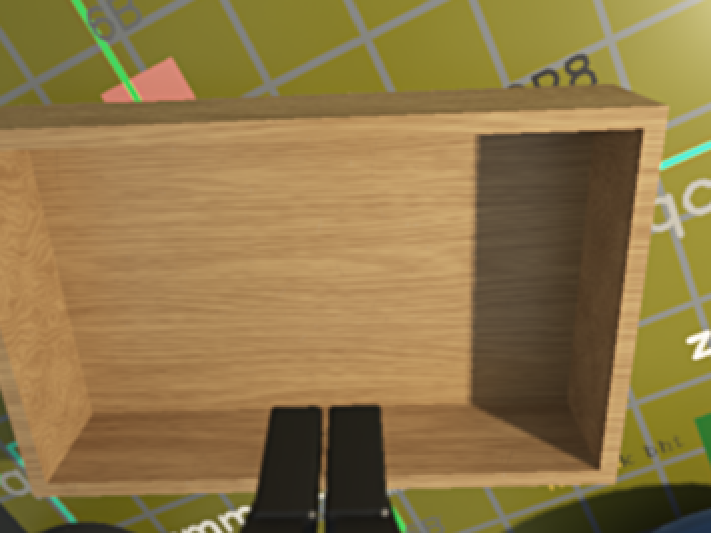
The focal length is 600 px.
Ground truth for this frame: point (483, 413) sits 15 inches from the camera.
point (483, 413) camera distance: 15 inches.
